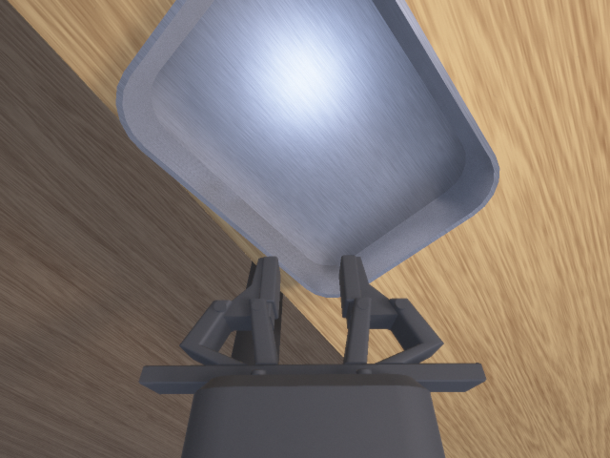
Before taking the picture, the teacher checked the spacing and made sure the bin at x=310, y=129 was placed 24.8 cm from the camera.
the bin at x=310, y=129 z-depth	24.8 cm.
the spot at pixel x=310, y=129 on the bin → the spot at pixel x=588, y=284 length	35.9 cm.
